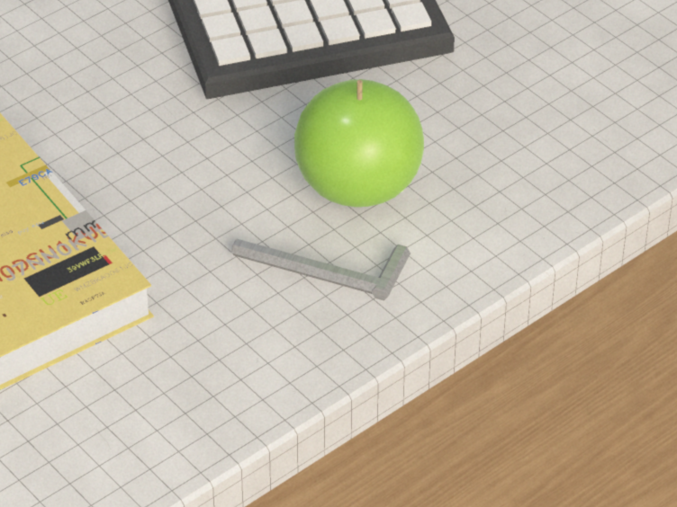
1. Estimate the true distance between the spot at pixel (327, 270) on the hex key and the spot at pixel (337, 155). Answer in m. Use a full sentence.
The straight-line distance between the spot at pixel (327, 270) on the hex key and the spot at pixel (337, 155) is 0.053 m.
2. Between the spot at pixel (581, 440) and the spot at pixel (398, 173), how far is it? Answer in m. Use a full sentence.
The vector from the spot at pixel (398, 173) to the spot at pixel (581, 440) has a length of 1.027 m.
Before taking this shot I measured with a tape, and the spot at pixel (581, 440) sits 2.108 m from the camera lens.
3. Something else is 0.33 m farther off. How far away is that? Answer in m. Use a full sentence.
It works out to 2.438 m.
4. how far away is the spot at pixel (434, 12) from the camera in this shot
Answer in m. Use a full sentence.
The spot at pixel (434, 12) sits 1.229 m from the camera.
